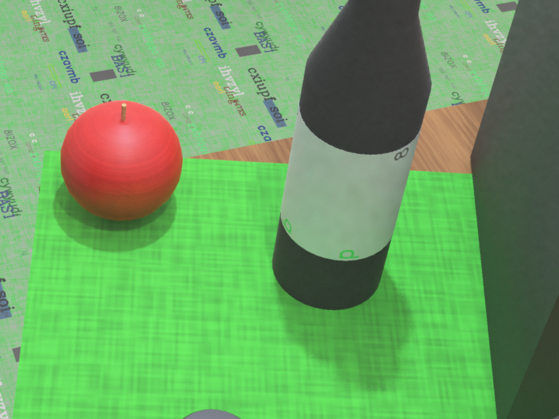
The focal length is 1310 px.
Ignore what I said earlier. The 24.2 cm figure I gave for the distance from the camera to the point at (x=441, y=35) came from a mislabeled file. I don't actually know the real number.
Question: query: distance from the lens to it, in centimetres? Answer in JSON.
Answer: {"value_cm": 236.7}

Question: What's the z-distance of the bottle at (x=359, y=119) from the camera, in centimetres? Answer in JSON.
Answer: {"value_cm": 59.6}

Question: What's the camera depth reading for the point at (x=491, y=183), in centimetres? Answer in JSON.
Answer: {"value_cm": 72.5}

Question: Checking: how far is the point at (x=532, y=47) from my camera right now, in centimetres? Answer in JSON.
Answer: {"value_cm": 66.4}

